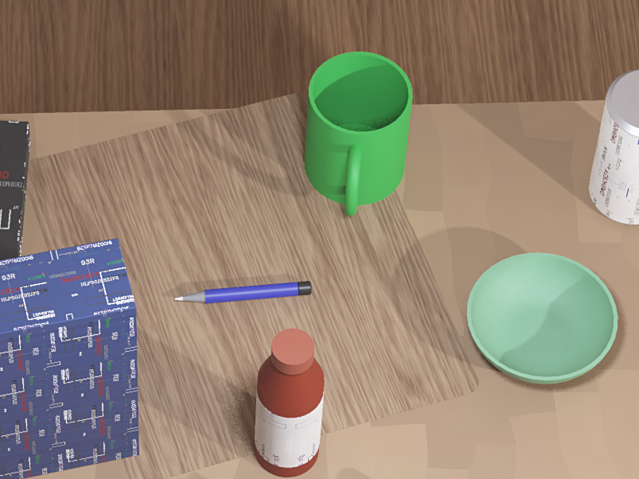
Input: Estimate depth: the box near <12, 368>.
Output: About 6.7 feet.
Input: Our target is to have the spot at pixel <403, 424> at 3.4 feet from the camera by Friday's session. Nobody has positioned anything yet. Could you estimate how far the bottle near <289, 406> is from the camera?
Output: About 6.9 feet.
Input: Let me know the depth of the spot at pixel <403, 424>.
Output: About 7.2 feet.
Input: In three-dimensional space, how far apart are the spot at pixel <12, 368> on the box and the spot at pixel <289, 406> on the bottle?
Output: About 0.7 feet.
